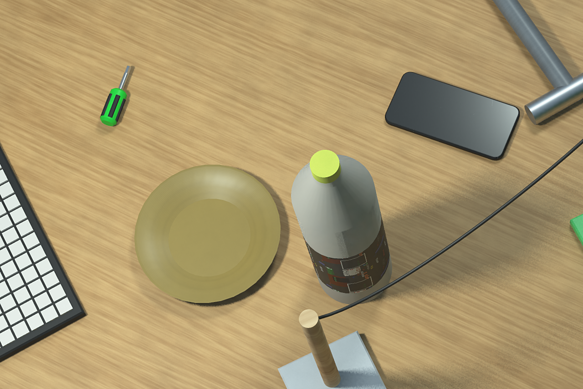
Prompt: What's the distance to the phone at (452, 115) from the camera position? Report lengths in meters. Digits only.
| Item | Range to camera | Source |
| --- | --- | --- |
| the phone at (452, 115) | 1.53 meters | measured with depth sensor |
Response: 1.53

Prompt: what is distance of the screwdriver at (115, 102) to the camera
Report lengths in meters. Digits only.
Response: 1.57

